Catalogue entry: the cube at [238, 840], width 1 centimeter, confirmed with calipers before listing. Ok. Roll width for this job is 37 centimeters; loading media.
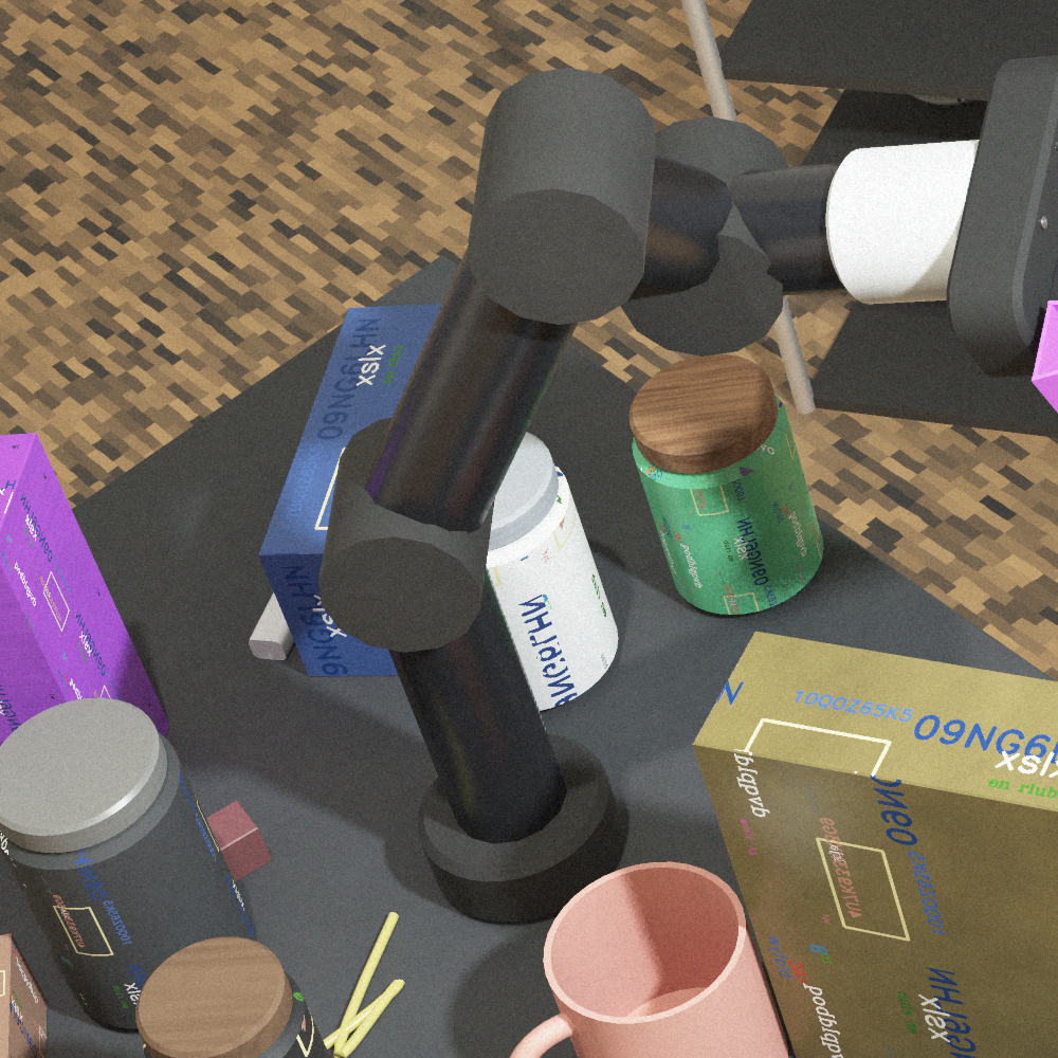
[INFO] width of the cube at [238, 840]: 1 centimeter
